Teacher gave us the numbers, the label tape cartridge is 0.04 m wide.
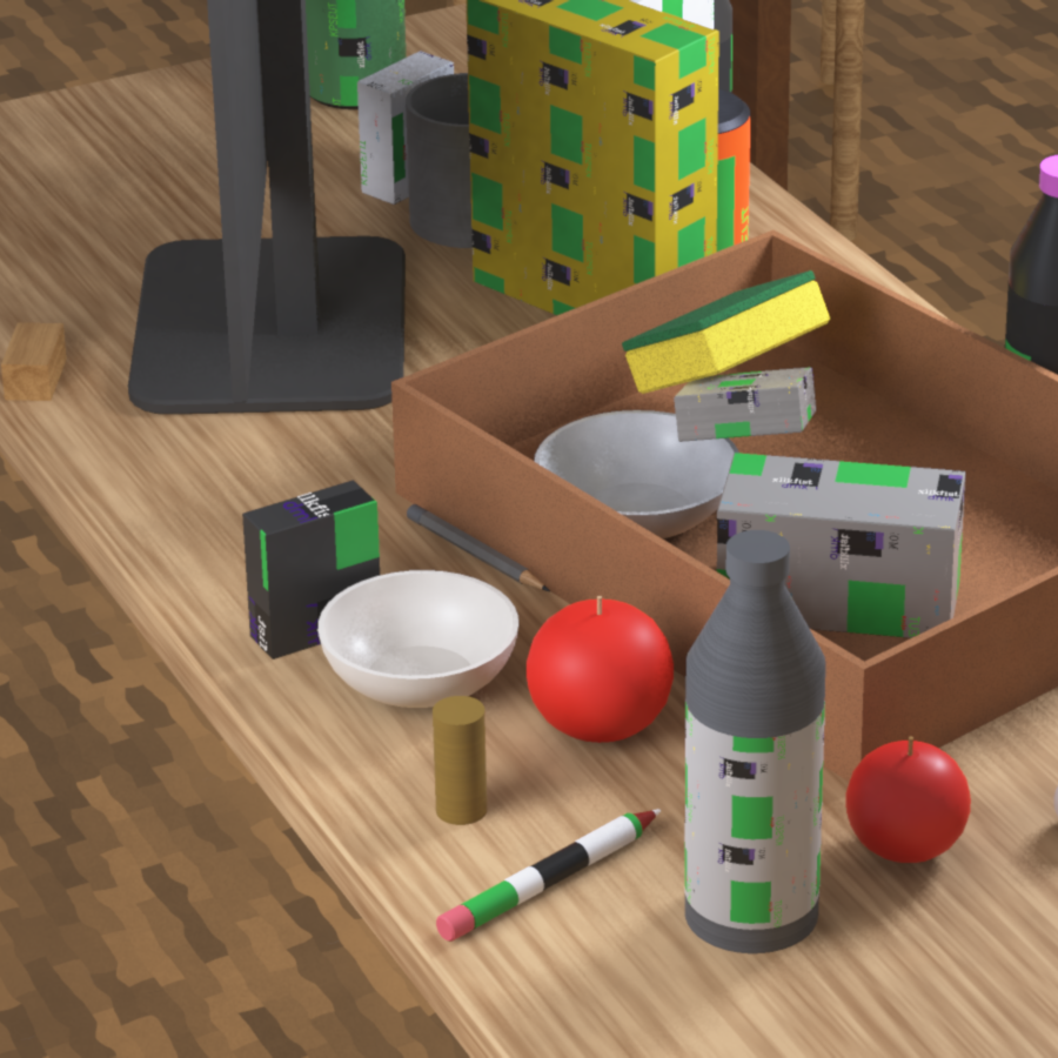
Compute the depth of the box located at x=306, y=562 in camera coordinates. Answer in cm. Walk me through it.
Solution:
Physical span ≈ 7.4 cm
Opposite edges: (246, 573), (378, 565)
Apparent span = √((378 - 246)² + (573 - 565)²) = 132 px
Focal length ≈ 3880 px
Distance from the camera = focal length × physical span / apparent span = 3880 × 7.4 / 132 = 217.5 cm
